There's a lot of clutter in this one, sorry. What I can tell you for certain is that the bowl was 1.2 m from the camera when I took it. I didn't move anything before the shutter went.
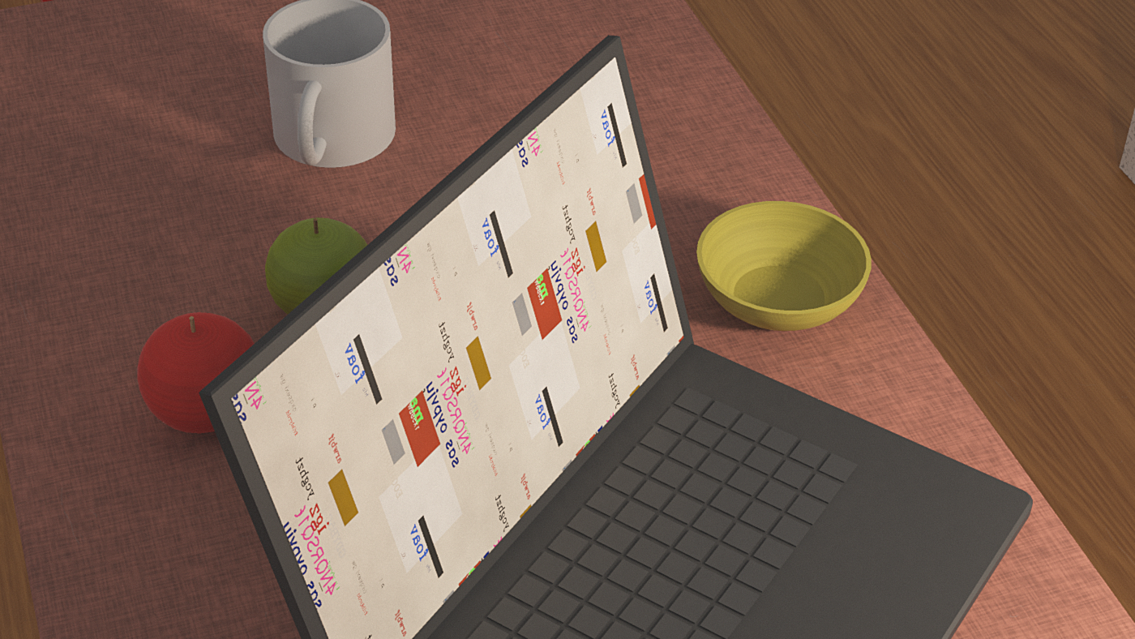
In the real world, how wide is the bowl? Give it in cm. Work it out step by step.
Depth = 120.0 cm (from the question)
Opposite edges: (699, 265), (870, 265)
Size in pixels = 870 - 699 = 171 px
Focal length ≈ 1920 px
Actual size = depth * size in pixels / focal length = 120.0 * 171 / 1920 = 10.7 cm
